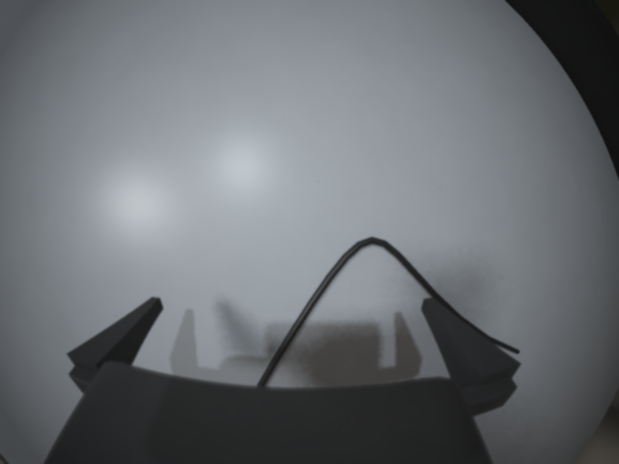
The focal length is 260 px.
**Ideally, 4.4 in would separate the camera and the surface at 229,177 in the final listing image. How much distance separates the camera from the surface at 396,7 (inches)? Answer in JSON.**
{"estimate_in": 6.2}

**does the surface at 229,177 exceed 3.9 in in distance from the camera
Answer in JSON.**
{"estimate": true}

